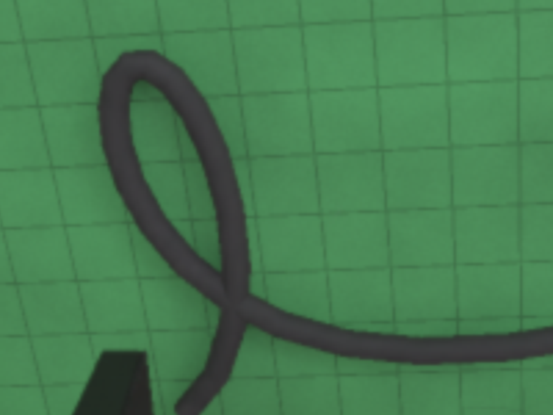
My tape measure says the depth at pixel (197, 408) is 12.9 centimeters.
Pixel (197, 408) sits 12.9 centimeters from the camera.
